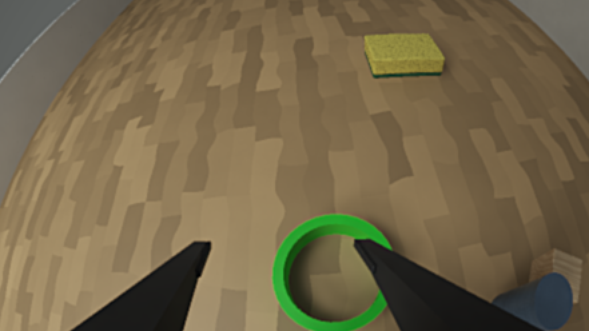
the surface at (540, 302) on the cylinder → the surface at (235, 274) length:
23.5 centimetres
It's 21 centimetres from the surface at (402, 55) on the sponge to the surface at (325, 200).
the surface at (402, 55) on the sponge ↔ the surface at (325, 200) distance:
21 centimetres
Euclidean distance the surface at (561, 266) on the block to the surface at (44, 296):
56 centimetres
